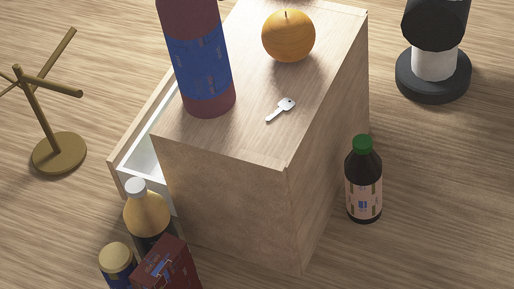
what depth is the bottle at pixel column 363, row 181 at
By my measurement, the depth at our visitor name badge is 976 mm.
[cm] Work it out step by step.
Real size ≈ 5.6 cm
Opposite edges: (344, 178), (382, 178)
Apparent size = 382 - 344 = 38 px
Focal length ≈ 800 px
Depth = focal length × real size / apparent size = 800 × 5.6 / 38 = 117.9 cm
